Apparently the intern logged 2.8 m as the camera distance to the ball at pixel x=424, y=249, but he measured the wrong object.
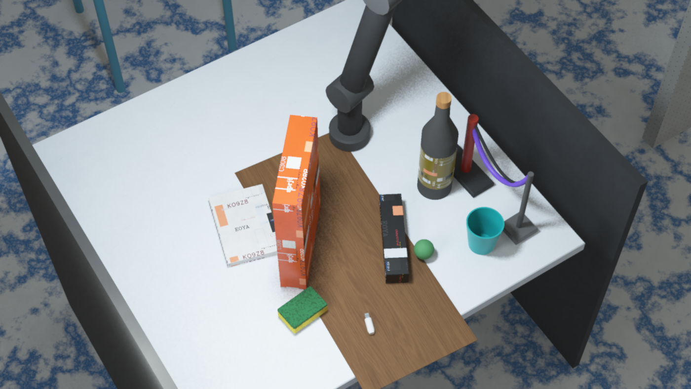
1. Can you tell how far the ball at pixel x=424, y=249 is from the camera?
About 2.33 m
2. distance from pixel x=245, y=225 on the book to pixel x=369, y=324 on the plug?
About 0.35 m
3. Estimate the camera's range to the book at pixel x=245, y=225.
About 2.4 m
